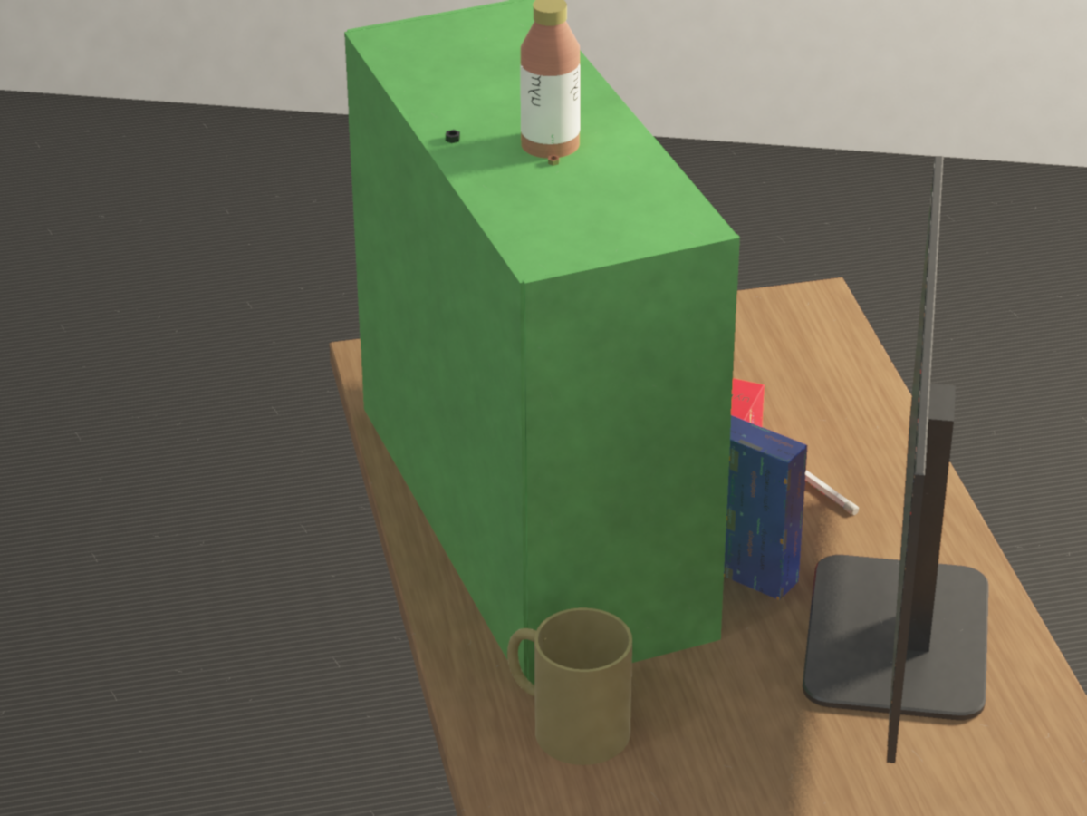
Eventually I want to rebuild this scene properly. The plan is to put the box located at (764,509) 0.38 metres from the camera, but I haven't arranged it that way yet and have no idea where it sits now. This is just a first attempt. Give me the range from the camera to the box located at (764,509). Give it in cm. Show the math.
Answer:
Physical span ≈ 7.3 cm
Opposite edges: (727, 506), (802, 510)
Span in pixels = sqrt((802 - 727)^2 + (510 - 506)^2) = 75 px
Focal length ≈ 2650 px
Depth = focal length * physical span / span in pixels = 2650 * 7.3 / 75 = 257.9 cm
